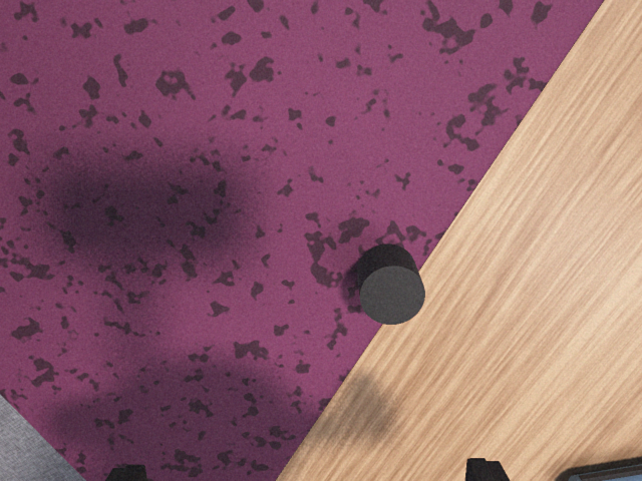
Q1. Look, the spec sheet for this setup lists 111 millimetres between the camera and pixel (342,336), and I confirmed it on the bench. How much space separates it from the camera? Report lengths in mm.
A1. From what you told me, 111 millimetres.

